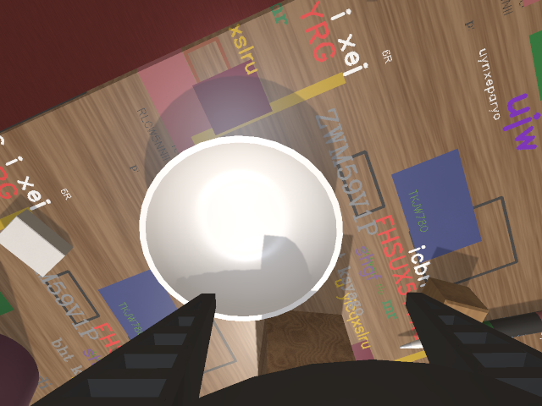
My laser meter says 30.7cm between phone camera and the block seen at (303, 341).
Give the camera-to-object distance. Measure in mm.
307 millimetres
